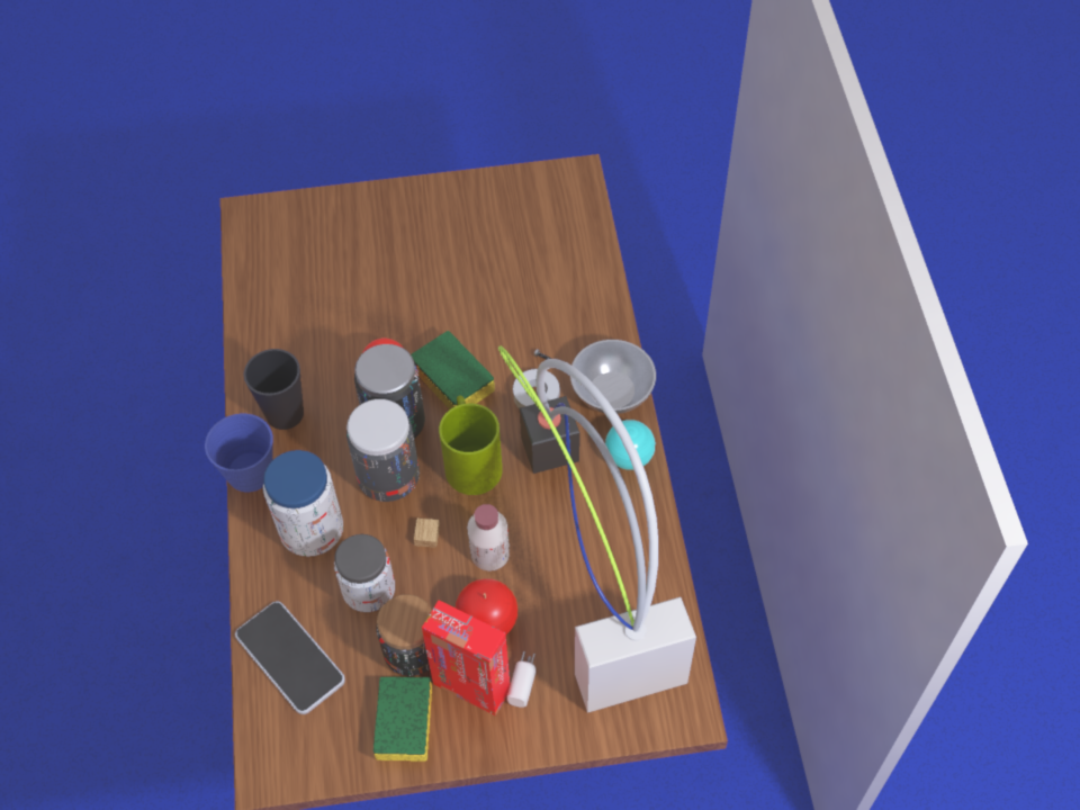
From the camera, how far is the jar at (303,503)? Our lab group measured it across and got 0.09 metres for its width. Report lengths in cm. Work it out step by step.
Physical span = 9.0 cm (your figure)
Edge pixels: (272, 513), (335, 492)
Span in pixels = √((335 − 272)² + (513 − 492)²) = 66 px
Focal length ≈ 1420 px
Depth = focal length × physical span / span in pixels = 1420 × 9.0 / 66 = 193.6 cm
